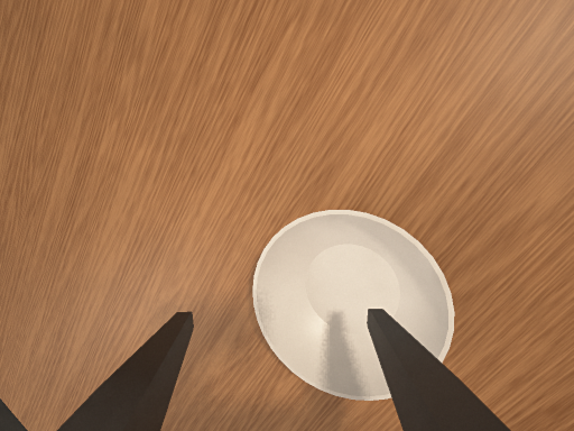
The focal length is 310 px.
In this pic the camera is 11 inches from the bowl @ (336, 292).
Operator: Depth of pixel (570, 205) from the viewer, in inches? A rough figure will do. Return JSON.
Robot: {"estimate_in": 8}
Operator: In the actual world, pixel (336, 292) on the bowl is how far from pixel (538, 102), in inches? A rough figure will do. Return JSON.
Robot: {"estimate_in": 8}
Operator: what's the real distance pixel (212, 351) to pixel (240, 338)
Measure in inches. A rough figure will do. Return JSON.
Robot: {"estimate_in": 2}
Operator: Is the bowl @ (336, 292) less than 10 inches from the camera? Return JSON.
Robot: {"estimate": false}
